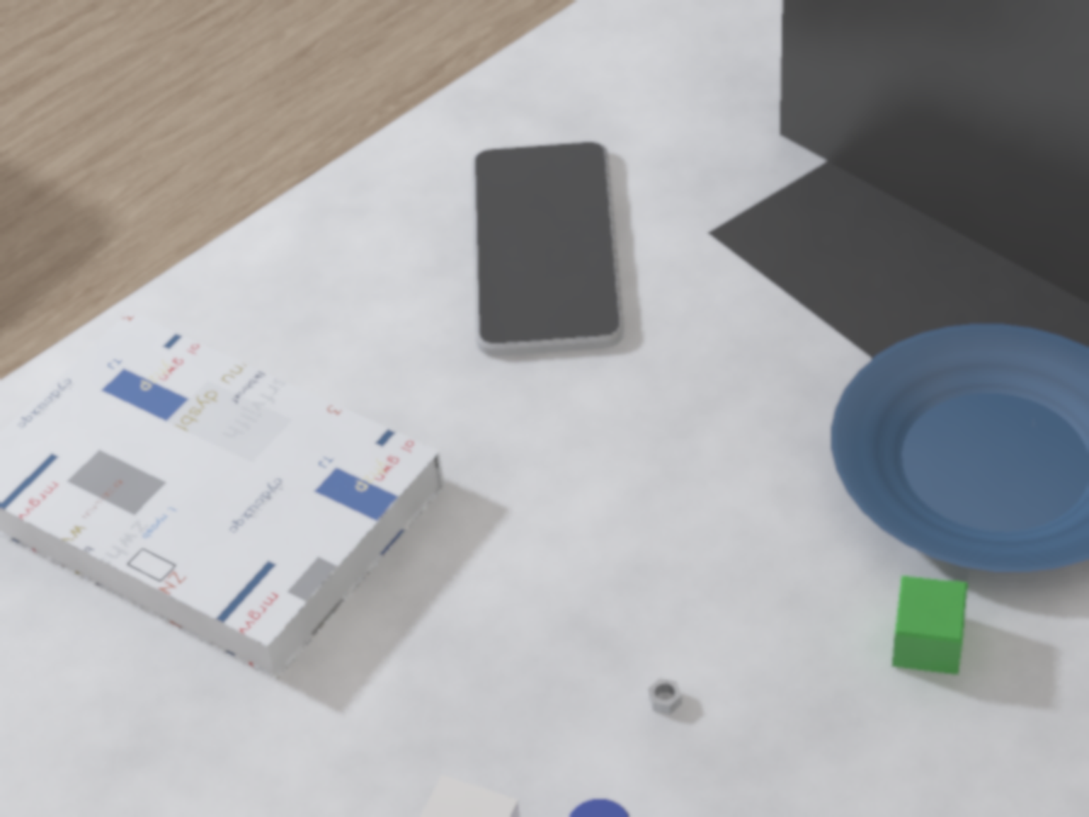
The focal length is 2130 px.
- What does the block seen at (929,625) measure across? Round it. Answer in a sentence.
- The physical width of the block seen at (929,625) comes out to 3 cm.
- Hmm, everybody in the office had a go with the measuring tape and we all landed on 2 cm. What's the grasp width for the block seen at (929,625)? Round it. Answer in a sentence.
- The width of the block seen at (929,625) is 2 cm.
